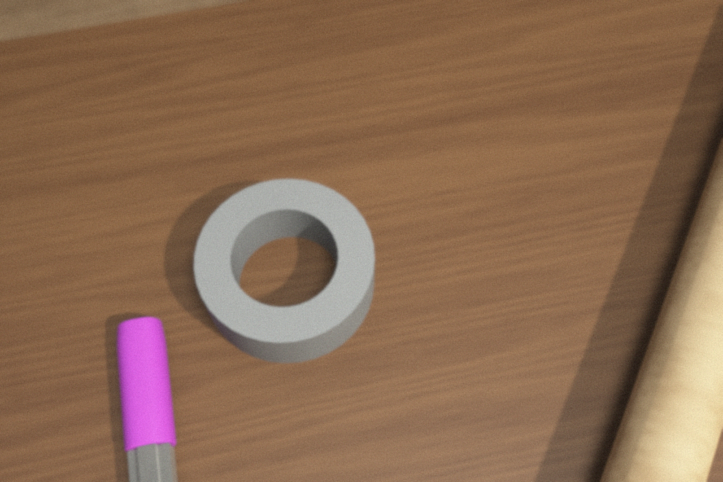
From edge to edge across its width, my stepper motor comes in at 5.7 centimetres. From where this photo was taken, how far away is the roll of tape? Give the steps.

Real size: about 5.3 cm
Edges: (194, 271), (374, 271)
Size in the image = 374 - 194 = 180 px
Focal length: about 820 px
Distance from the camera = focal length * real size / size in the image = 820 * 5.3 / 180 = 24.1 cm
